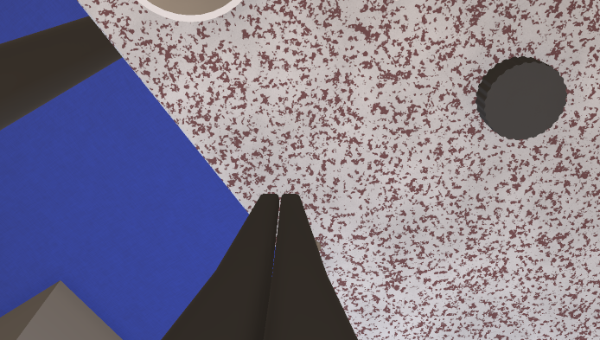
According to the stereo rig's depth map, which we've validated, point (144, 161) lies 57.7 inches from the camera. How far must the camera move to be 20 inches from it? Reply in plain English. That would be 37.7 inches.
